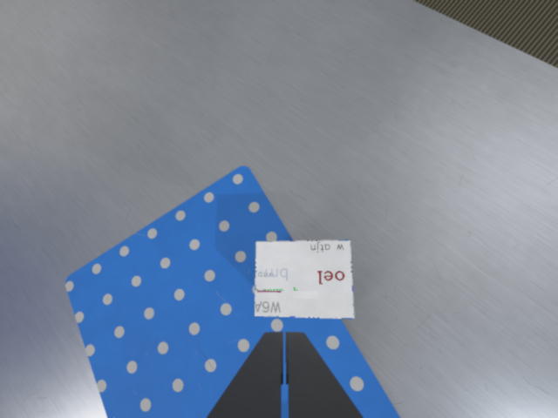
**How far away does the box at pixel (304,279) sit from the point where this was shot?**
Maybe 21.7 centimeters.

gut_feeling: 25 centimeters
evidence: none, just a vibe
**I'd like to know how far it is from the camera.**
About 21.7 centimeters from the camera.

